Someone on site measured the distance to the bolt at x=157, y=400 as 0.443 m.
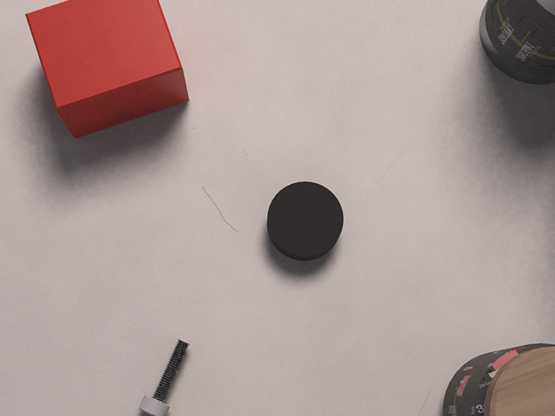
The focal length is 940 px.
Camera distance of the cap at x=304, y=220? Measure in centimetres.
Depth: 45.7 cm.
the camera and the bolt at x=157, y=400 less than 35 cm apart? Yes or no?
no
